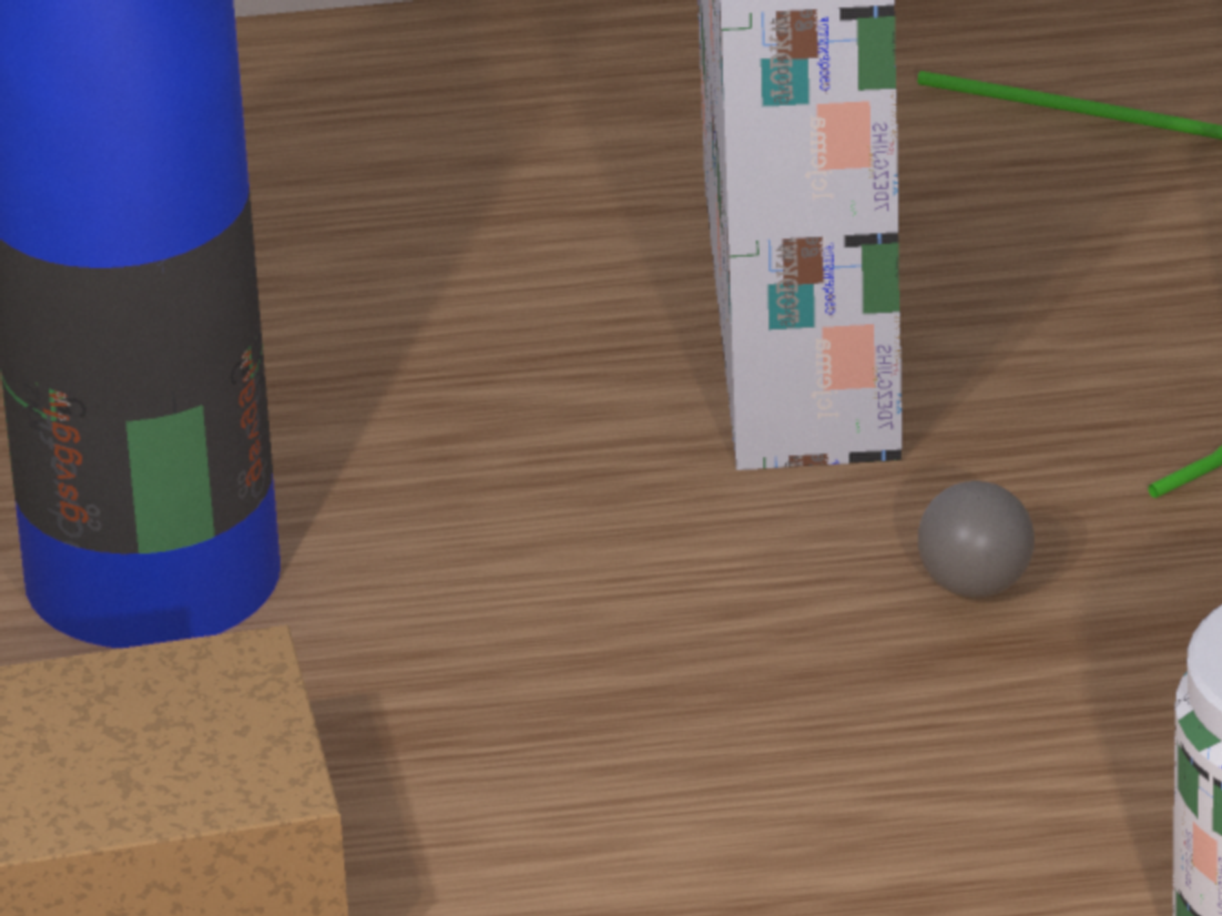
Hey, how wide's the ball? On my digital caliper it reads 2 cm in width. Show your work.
True size ≈ 2.0 cm (as stated)
Answer: 2.0 cm
